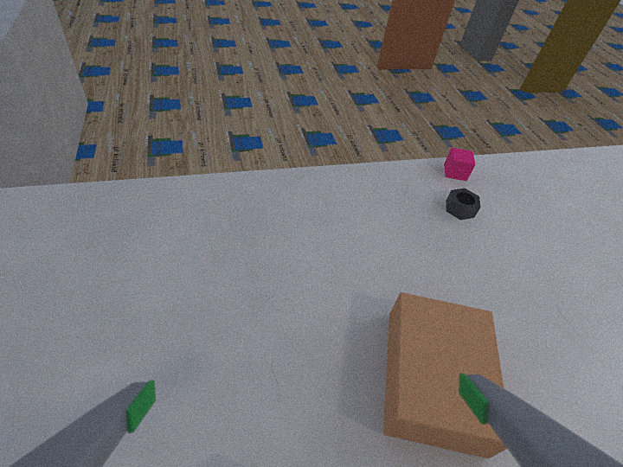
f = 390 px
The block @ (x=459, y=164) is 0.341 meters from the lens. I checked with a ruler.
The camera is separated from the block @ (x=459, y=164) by 0.341 meters.
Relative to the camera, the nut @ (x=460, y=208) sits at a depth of 0.311 meters.
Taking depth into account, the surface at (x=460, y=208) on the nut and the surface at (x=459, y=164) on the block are 0.051 meters apart.
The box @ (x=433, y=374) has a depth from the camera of 0.199 meters.
